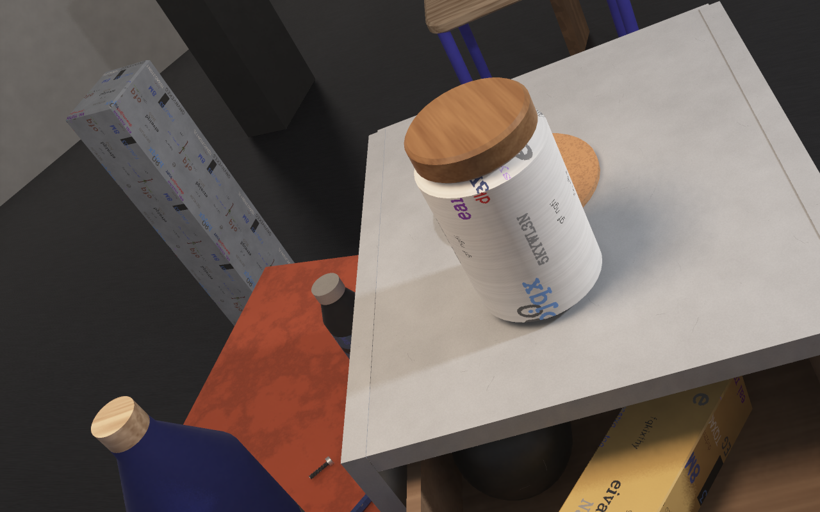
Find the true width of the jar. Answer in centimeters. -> 6.7
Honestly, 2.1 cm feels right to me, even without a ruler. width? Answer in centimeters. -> 6.7
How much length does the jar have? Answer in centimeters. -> 12.5
